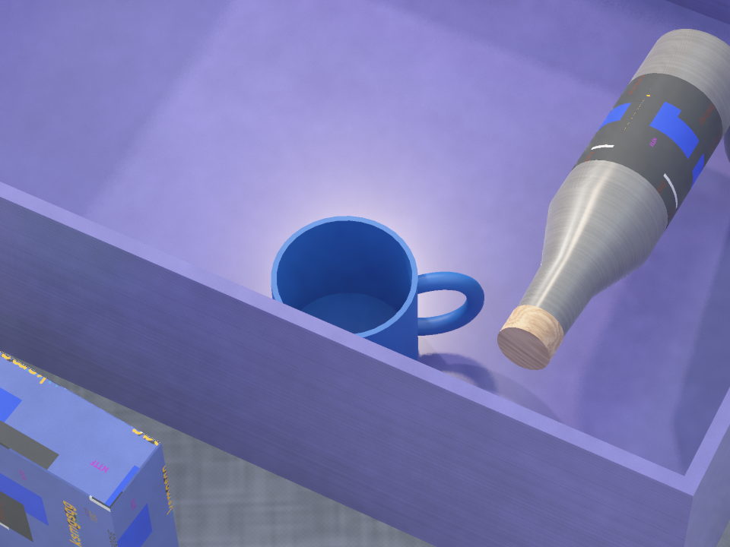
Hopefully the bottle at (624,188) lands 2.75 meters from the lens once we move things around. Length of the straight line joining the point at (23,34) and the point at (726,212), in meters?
0.44
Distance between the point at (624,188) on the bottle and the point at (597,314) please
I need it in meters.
0.11
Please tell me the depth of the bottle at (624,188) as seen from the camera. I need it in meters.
1.41
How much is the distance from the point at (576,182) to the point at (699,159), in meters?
0.08
